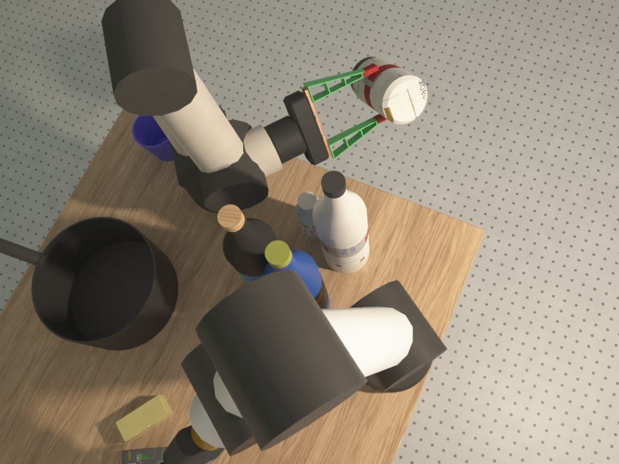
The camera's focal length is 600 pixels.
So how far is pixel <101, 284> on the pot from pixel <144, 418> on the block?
24.7 cm
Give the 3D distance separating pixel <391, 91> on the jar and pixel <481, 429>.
98 cm
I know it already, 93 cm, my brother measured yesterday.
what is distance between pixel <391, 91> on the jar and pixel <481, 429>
93 cm
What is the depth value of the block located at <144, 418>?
88 cm
